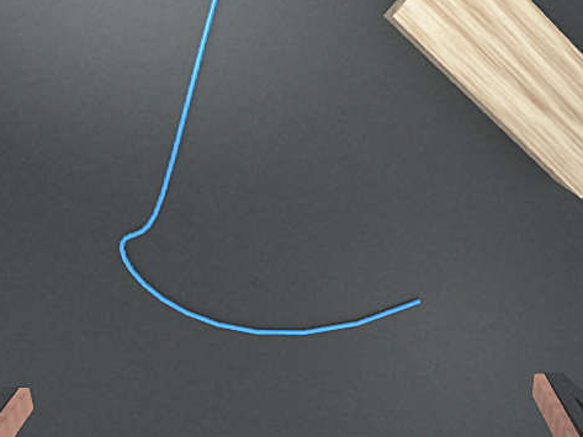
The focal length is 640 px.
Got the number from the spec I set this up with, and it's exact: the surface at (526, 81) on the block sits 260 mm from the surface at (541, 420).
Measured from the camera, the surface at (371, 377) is 453 mm away.
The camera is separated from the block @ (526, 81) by 344 mm.
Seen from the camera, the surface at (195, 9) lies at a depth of 378 mm.
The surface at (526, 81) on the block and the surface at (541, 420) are 260 mm apart.
